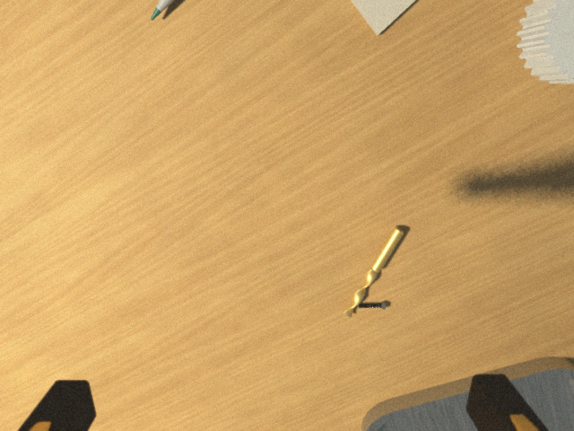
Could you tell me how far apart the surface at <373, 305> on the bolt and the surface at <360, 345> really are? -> approx. 0.036 m
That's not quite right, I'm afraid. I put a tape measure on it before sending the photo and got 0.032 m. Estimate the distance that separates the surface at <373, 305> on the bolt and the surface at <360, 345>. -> 0.032 m
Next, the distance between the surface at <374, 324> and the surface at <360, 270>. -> approx. 0.039 m
